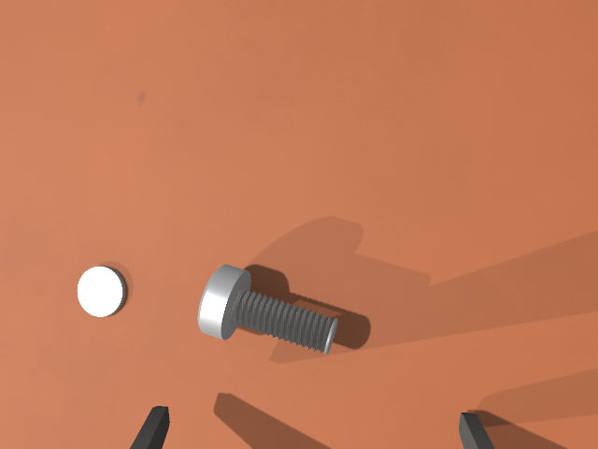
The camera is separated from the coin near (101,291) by 0.181 metres.
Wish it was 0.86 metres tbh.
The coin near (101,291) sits 0.181 metres from the camera.
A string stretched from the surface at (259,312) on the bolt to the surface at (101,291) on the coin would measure 0.065 metres.
